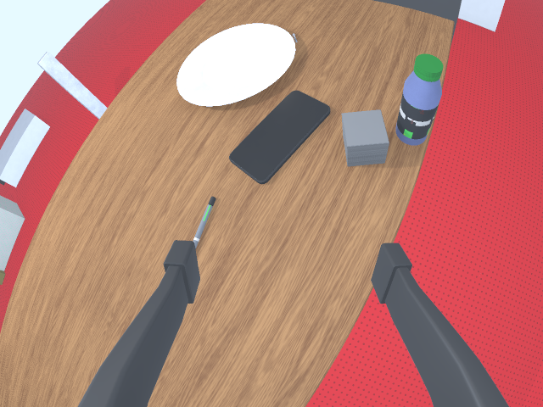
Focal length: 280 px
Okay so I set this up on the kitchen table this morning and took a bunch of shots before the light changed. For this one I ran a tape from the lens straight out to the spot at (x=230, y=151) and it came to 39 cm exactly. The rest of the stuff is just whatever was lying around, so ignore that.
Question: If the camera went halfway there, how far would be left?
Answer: That comes to 19.5 cm.

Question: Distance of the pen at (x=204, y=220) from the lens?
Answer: 35.3 cm.

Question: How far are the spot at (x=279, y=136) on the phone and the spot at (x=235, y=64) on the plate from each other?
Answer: Straight line: 19.3 cm.

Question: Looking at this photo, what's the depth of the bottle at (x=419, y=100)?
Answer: The depth is 25.1 cm.

